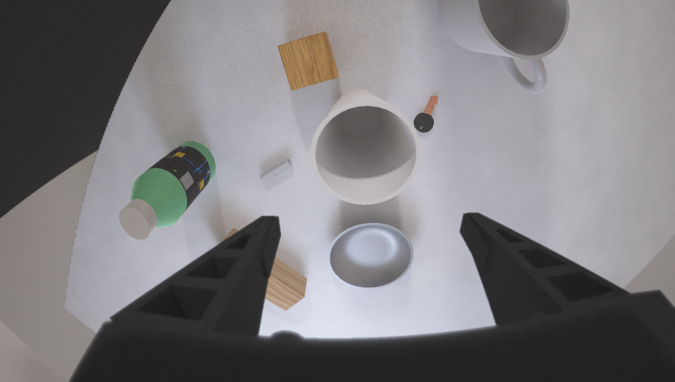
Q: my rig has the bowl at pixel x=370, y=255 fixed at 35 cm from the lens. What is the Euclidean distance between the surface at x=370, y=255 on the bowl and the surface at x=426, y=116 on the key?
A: 16.8 cm
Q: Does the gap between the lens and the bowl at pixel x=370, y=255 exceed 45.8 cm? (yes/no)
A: no
